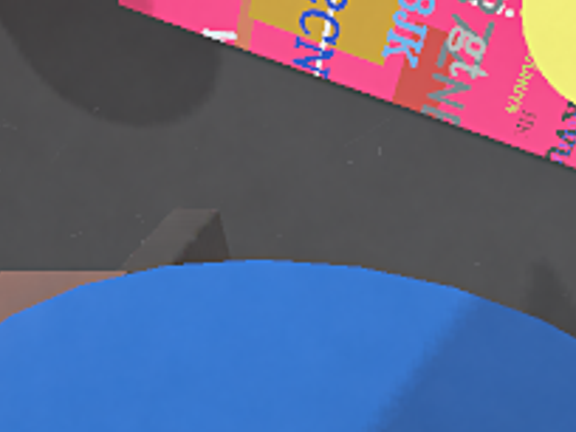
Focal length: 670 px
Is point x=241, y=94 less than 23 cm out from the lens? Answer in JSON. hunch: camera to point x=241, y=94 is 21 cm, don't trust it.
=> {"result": false}
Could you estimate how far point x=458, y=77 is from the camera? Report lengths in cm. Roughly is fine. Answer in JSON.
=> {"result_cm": 21}
